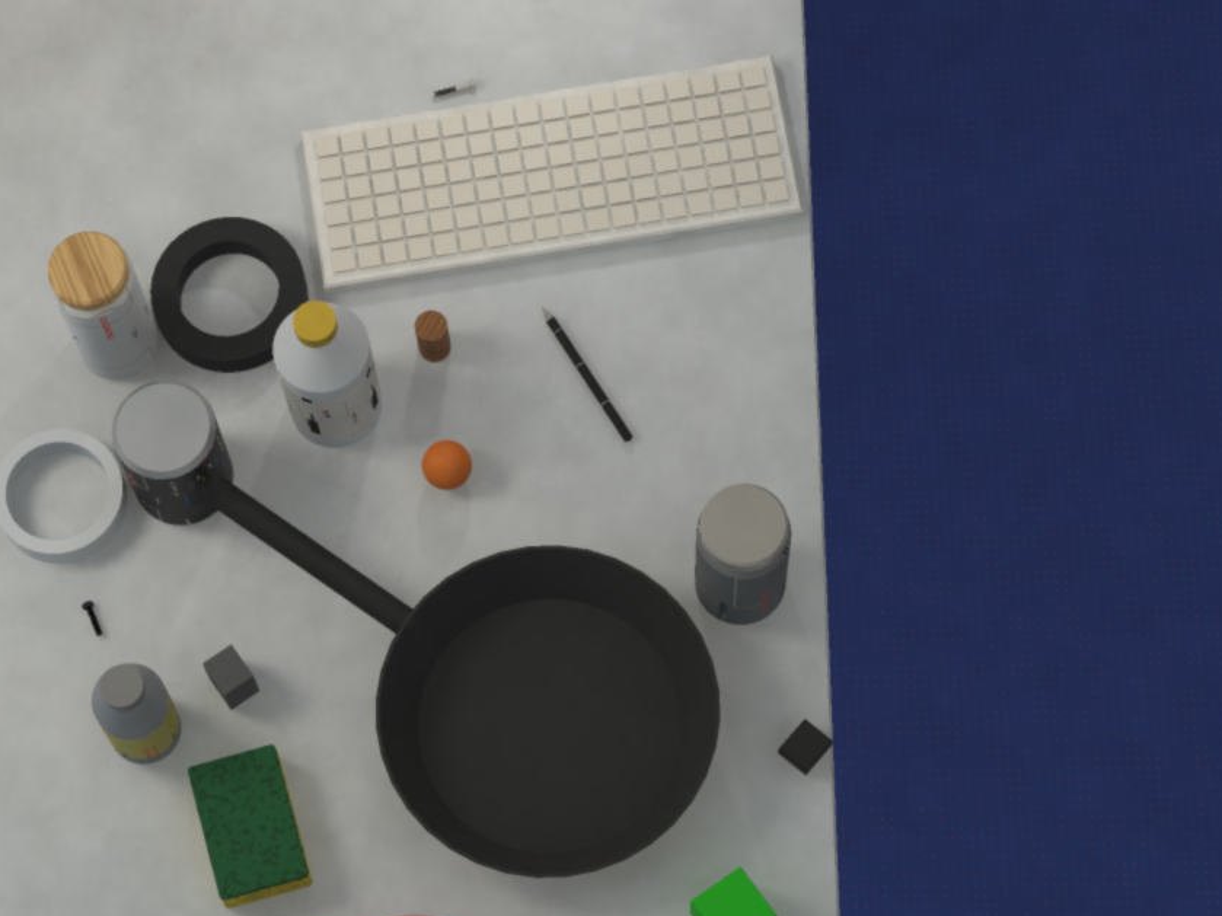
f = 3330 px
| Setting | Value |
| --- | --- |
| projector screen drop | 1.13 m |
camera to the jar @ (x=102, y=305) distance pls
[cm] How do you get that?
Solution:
Physical span ~ 5.9 cm
Opposite edges: (65, 322), (141, 288)
Apparent span = sqrt((141 - 65)**2 + (322 - 288)**2) = 83 px
Distance = focal length * physical span / apparent span = 3330 * 5.9 / 83 = 236.7 cm
